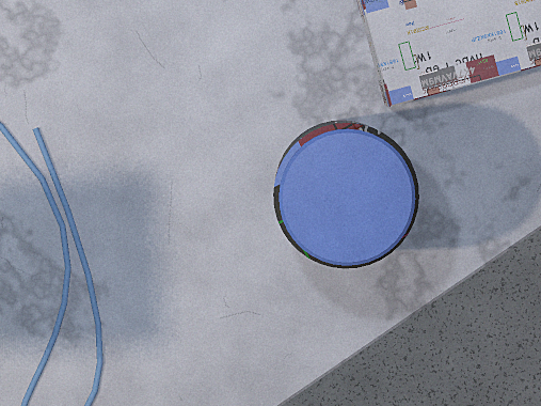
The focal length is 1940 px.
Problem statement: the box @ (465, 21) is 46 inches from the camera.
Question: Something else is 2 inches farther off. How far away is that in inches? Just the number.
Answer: 48

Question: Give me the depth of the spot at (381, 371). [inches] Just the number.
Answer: 85.1

